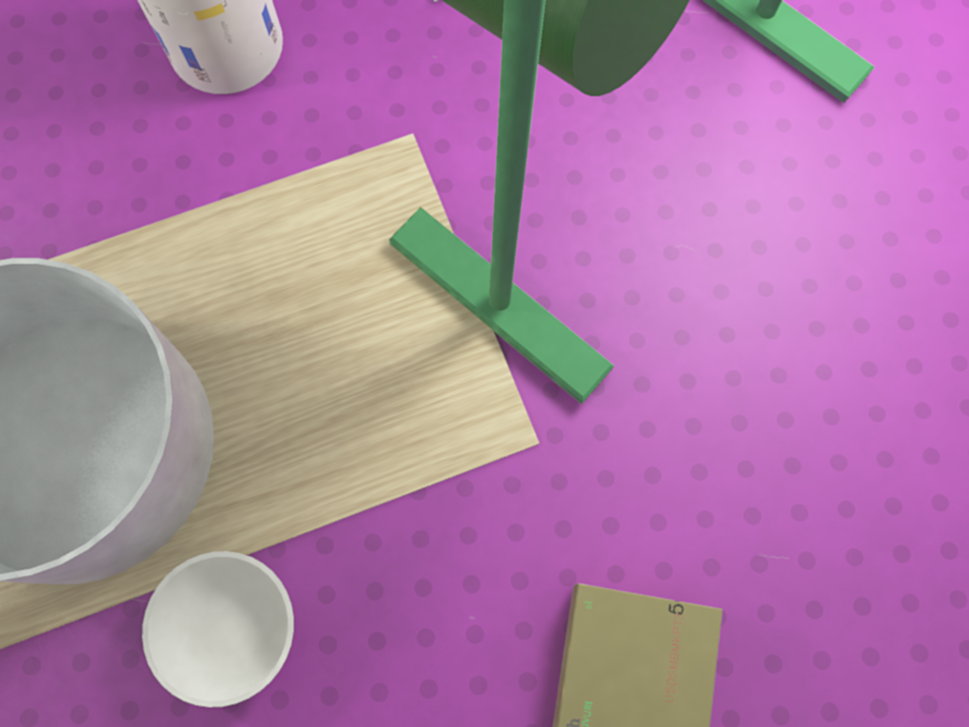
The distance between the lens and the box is 21.2 inches.
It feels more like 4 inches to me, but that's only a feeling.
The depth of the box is 21.2 inches.
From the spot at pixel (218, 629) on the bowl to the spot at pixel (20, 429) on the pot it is 6.8 inches.
